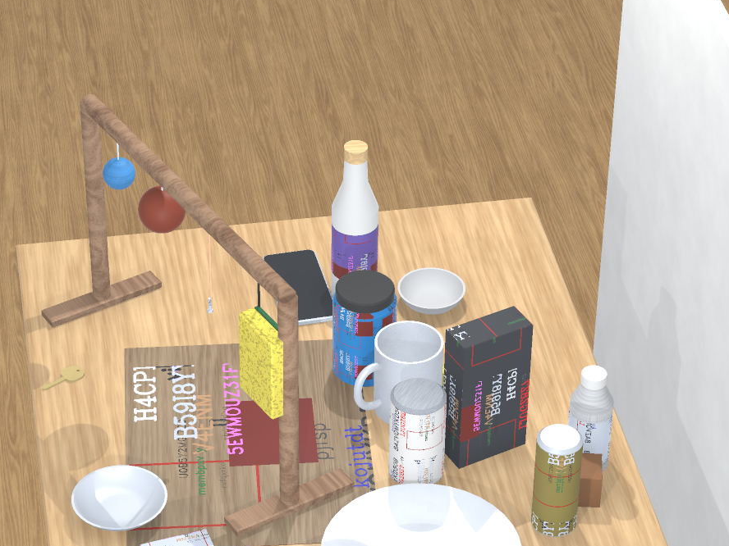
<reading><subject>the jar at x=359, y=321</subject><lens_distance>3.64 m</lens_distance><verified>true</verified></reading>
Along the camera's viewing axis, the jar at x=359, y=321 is 3.64 m out.
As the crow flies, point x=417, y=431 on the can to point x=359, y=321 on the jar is 0.24 m.
